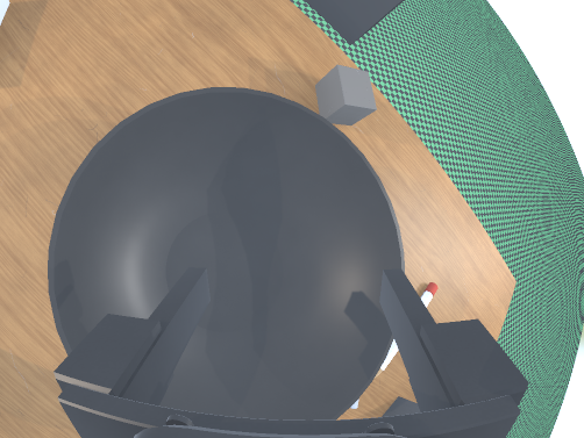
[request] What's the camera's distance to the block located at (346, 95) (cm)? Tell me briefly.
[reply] Maybe 22 cm.
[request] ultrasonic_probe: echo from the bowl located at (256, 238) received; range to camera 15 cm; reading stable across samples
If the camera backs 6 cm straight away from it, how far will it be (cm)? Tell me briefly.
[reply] Going by the figure you gave, it's 21 cm.
